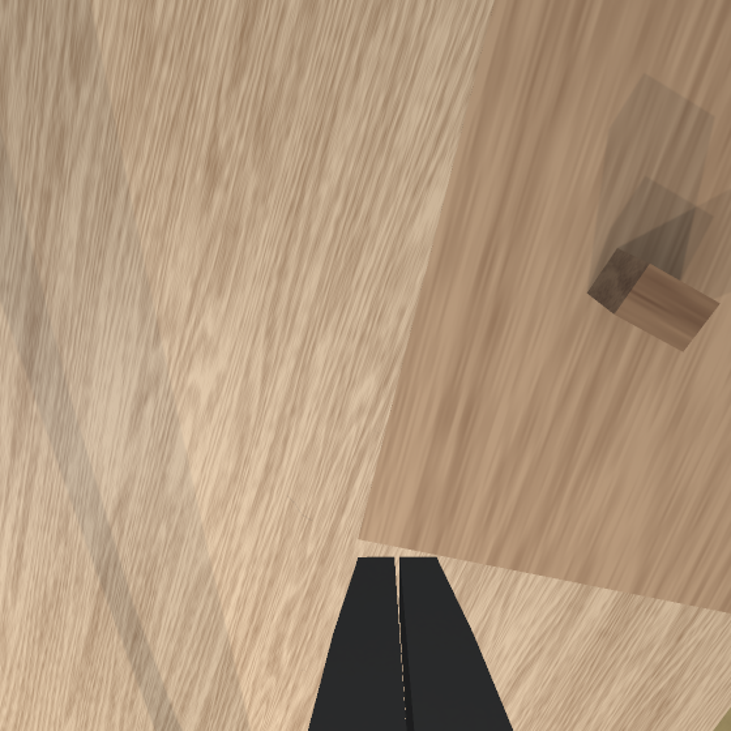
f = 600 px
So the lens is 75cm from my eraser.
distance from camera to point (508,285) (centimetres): 31.6
